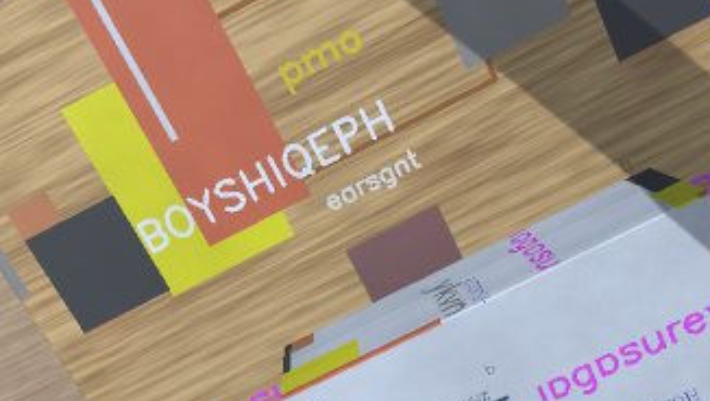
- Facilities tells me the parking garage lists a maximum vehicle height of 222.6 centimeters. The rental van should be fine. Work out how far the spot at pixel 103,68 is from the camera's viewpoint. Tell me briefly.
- About 31.4 centimeters from the camera.
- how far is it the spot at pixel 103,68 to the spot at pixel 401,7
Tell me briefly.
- roughly 11.8 centimeters
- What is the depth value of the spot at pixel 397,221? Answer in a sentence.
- I'd estimate 33.3 centimeters.
